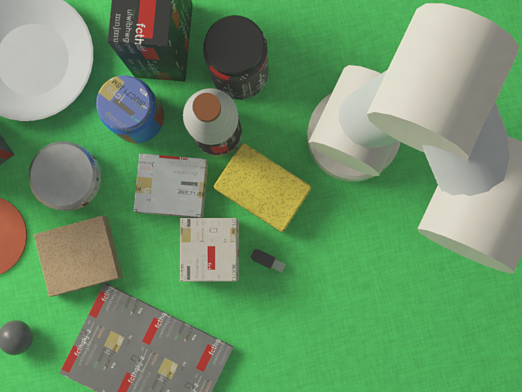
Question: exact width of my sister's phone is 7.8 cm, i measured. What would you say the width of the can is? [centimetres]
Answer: 8.8 cm

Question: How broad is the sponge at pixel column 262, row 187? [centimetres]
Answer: 6.7 cm

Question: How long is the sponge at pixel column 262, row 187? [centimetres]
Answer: 10.1 cm

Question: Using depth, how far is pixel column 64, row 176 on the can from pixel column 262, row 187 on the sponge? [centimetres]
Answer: 24.4 cm

